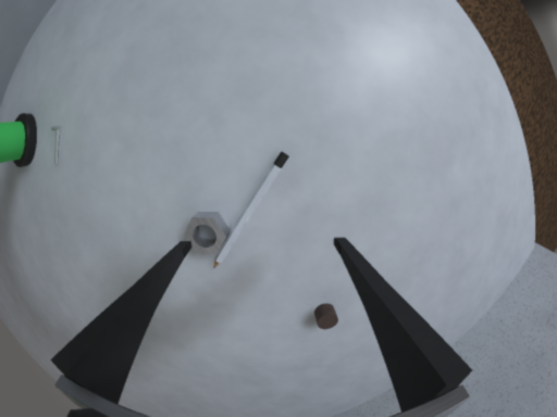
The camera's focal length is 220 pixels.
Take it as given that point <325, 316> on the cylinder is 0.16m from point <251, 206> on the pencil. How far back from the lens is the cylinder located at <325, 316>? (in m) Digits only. 0.239
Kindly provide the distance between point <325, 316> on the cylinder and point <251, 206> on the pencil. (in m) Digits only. 0.16
